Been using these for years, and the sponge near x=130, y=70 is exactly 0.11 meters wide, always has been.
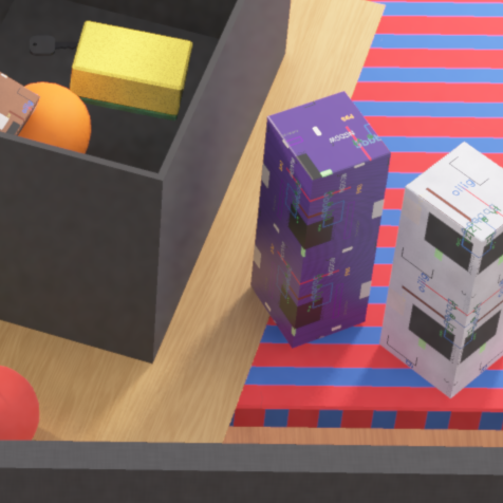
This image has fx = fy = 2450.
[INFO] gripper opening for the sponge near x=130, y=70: 0.11 meters
